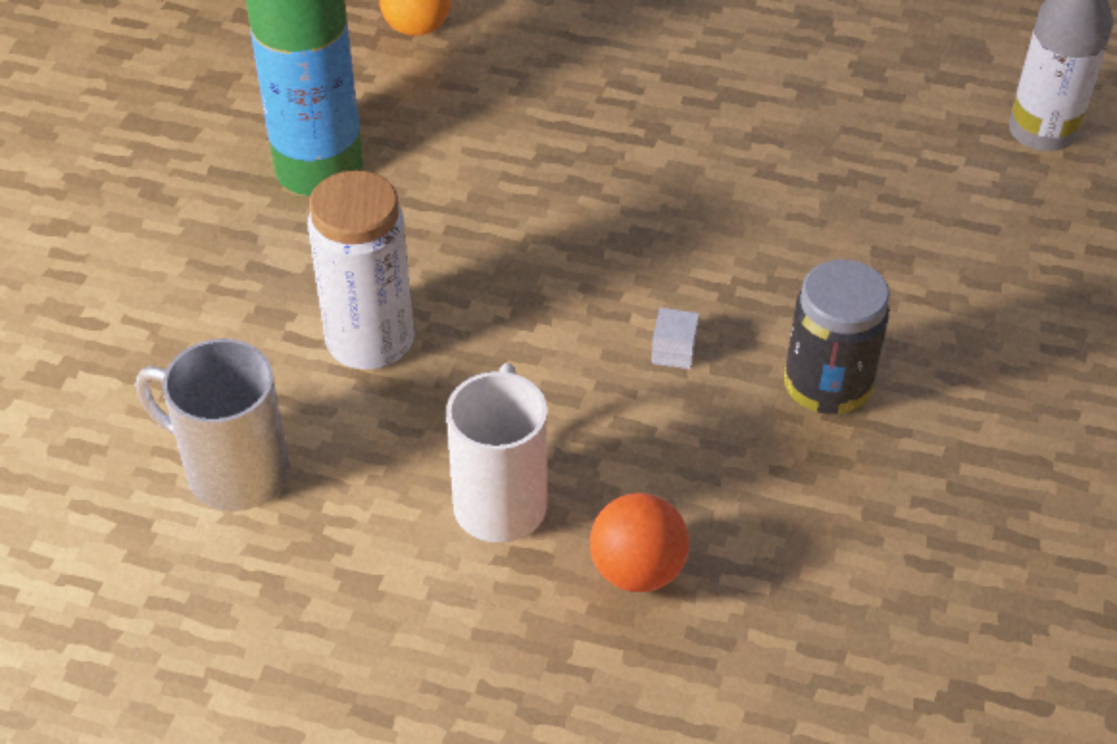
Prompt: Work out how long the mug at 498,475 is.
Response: 12 cm

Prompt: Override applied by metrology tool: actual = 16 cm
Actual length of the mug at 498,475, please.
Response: 16 cm

